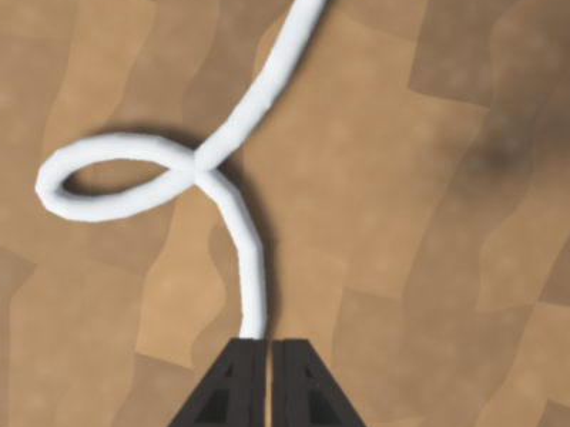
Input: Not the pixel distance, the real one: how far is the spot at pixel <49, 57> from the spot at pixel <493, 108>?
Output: 10.8 centimeters
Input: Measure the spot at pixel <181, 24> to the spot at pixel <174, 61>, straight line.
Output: 0.9 centimeters
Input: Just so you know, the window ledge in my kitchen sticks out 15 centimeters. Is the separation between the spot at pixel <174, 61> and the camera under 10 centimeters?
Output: no
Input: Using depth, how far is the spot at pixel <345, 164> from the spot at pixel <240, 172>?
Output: 2.7 centimeters
